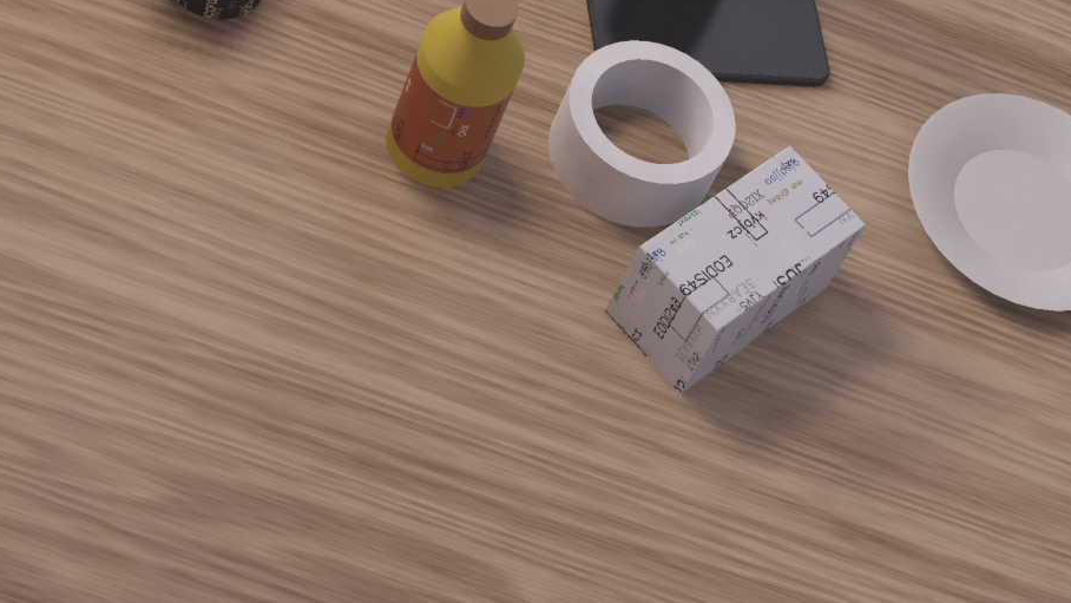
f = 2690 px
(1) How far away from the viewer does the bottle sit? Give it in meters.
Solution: The depth is 1.51 metres.
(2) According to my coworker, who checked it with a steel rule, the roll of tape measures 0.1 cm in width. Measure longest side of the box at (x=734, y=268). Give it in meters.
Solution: around 0.15 metres
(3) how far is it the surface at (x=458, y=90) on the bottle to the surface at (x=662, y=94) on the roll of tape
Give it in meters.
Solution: Somewhere around 0.18 metres.
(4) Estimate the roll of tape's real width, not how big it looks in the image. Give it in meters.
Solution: I think there's been a mix-up: it looks like 0.1 metres, not 0.1 cm.
